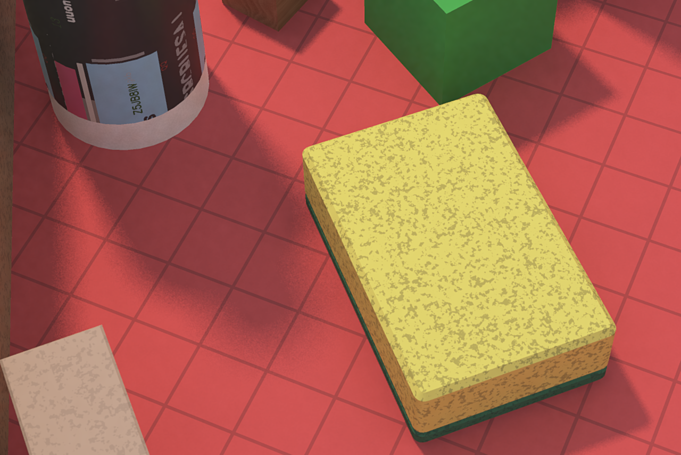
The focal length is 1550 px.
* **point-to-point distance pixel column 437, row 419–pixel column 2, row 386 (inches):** 5.5
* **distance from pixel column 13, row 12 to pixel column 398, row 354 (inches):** 8.8
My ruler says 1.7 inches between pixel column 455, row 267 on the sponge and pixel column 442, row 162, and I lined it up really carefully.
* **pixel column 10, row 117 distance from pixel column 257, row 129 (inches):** 3.7
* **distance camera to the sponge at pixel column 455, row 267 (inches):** 20.1
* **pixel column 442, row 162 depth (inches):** 21.1
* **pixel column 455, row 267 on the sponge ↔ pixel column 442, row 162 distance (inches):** 1.7
